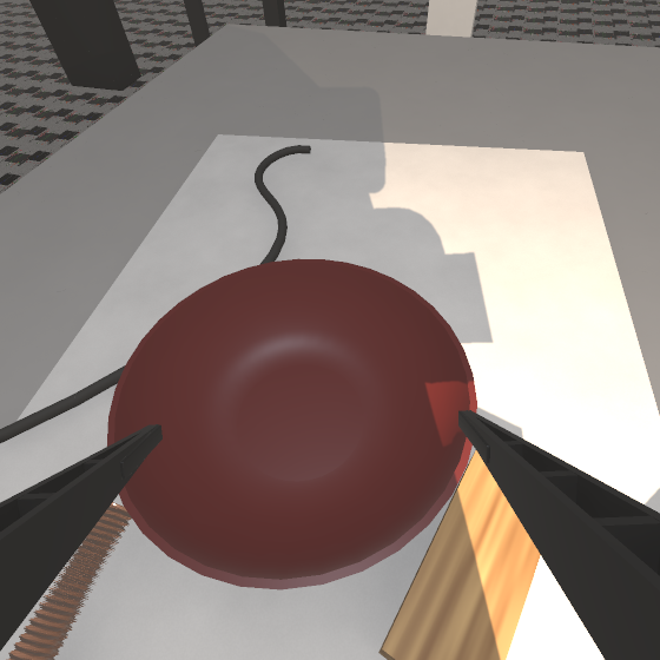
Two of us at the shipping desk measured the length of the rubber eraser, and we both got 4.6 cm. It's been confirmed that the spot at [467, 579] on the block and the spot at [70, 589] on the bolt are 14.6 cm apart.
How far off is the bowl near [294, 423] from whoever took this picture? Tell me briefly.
That's 22 cm.
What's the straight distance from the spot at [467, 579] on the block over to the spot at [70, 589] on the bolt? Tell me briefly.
Straight line: 14.6 cm.
